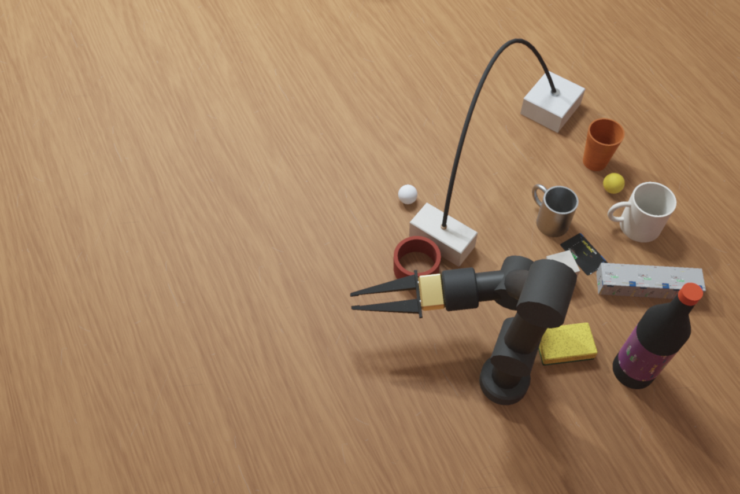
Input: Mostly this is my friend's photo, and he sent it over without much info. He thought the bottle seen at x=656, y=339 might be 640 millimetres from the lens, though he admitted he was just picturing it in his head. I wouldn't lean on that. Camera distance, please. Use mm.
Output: It's 1163 millimetres away.
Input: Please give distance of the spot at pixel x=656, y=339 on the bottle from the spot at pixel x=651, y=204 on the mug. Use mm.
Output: Close to 424 millimetres.
